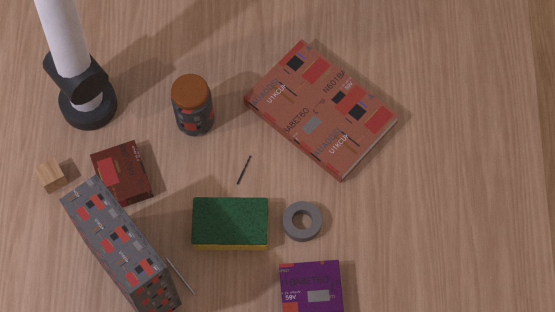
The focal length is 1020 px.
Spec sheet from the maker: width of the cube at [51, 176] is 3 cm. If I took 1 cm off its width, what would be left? 2 cm
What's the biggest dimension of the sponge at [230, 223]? about 10 cm
